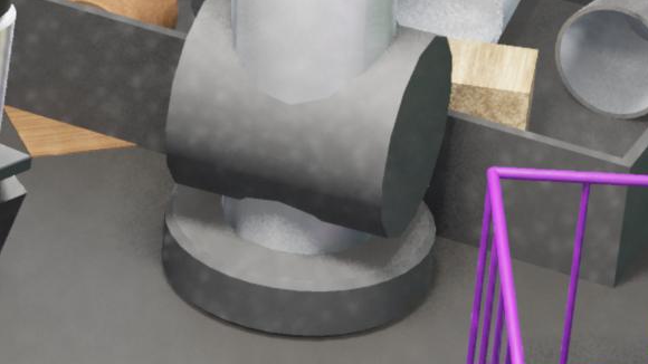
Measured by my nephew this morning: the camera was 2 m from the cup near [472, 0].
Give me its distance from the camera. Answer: 2 m
